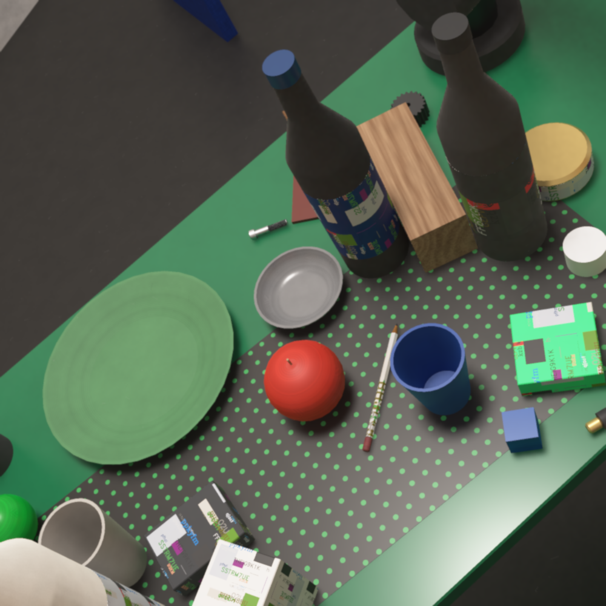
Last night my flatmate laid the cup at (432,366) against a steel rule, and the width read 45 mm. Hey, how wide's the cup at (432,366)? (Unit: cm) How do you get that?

Actual size = 4.5 cm (from the question)
So the width is 4.5 cm.
